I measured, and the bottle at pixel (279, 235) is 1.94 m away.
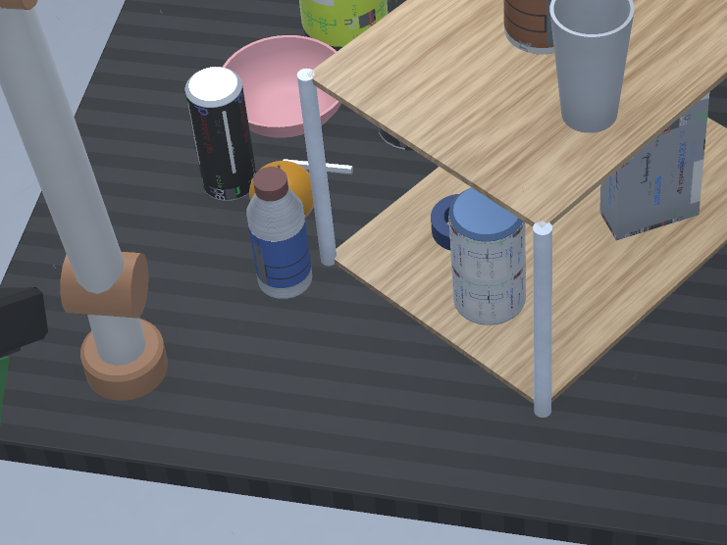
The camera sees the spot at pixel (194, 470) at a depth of 1.88 m.
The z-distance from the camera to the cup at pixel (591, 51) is 1.69 m.
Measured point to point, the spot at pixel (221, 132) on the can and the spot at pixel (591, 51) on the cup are 0.48 m apart.
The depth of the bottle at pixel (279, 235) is 1.94 m.
